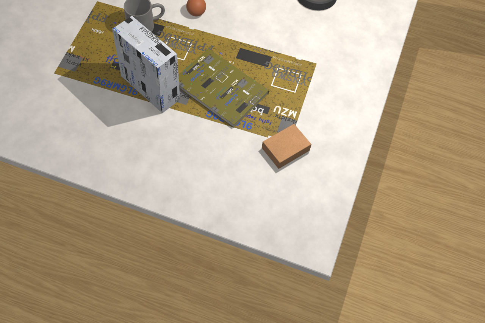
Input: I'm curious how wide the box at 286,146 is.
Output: I'd estimate 0.3 ft.
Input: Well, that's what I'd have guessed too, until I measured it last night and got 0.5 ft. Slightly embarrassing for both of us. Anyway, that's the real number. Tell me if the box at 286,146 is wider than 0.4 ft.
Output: yep
